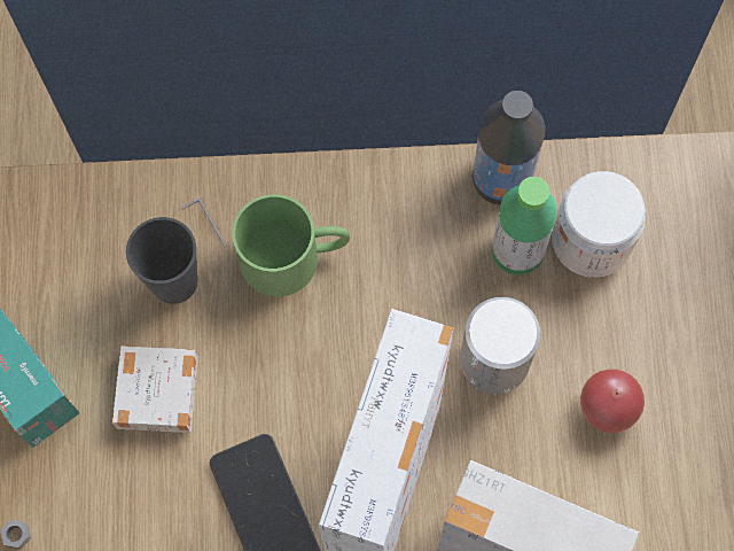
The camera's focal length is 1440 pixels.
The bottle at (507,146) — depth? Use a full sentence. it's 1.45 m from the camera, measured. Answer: The bottle at (507,146) is at a depth of 1.45 m.
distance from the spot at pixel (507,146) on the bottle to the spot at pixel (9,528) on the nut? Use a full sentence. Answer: As the crow flies, the spot at pixel (507,146) on the bottle to the spot at pixel (9,528) on the nut is 0.63 m.
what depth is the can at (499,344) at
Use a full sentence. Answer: Along the camera's viewing axis, the can at (499,344) is 1.42 m out.
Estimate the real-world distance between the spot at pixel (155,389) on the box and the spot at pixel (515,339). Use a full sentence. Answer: A string stretched from the spot at pixel (155,389) on the box to the spot at pixel (515,339) would measure 0.37 m.
